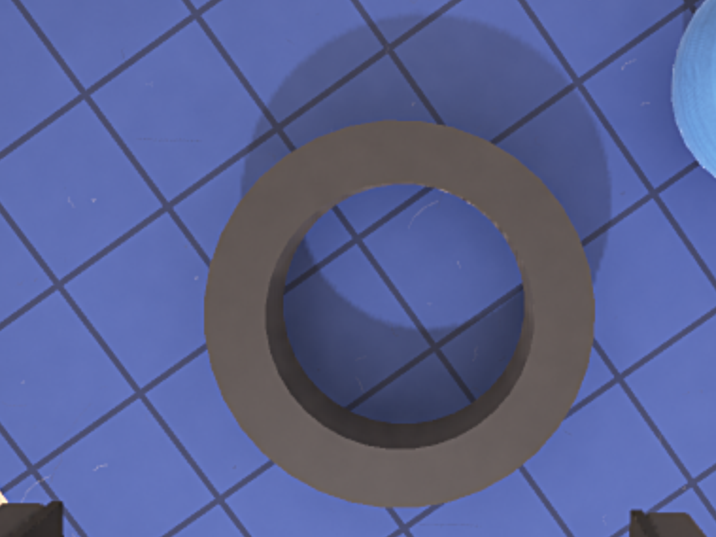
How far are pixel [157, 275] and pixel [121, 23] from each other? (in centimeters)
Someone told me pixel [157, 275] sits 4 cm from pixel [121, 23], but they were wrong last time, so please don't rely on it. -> 7.8
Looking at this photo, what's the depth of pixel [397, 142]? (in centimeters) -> 20.2
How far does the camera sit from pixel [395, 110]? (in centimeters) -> 22.5
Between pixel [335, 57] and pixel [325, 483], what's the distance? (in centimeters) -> 12.7
